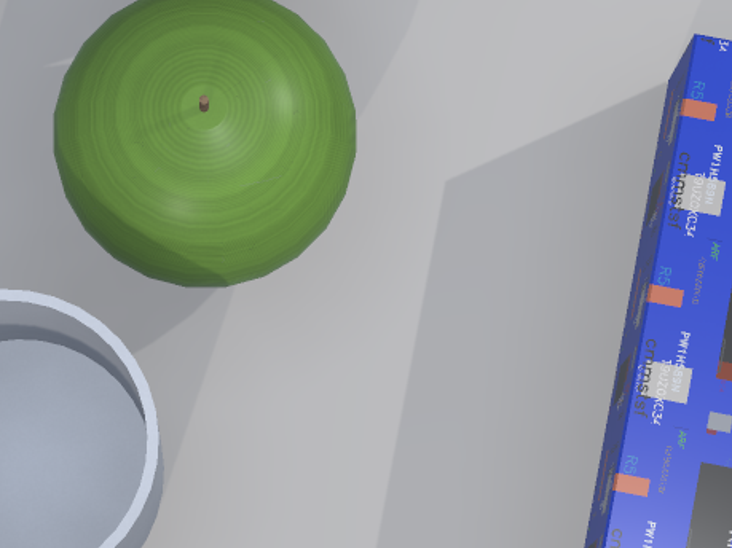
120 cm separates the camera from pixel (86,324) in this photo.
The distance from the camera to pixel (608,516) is 121.6 cm.
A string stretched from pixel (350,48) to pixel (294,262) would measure 8 cm.
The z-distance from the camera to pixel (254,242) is 122.8 cm.
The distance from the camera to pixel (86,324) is 120 cm.
